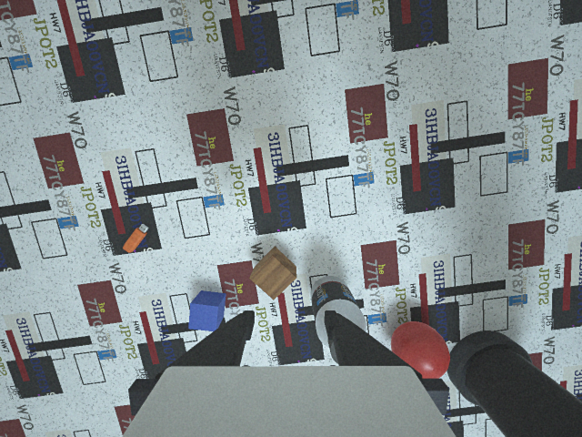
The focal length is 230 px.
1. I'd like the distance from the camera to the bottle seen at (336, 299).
The depth is 8.6 inches.
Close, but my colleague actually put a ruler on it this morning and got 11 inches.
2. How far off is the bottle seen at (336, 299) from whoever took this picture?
11 inches, going by the figure you gave.
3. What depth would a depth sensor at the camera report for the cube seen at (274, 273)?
Depth: 12 inches.
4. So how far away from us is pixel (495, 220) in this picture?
13.3 inches.
